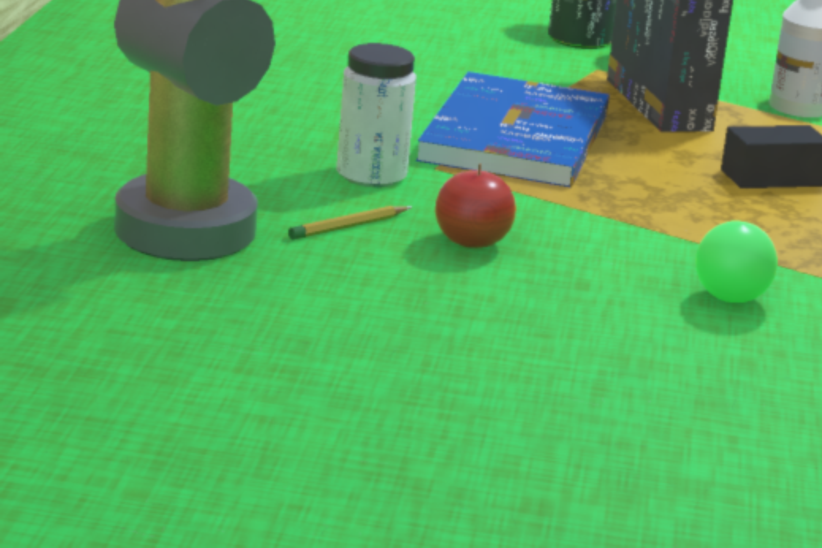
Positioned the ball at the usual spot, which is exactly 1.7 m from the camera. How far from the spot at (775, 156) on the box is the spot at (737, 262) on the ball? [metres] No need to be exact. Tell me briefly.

0.3 m

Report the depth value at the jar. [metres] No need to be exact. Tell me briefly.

Depth: 1.9 m.

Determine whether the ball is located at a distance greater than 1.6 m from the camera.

yes

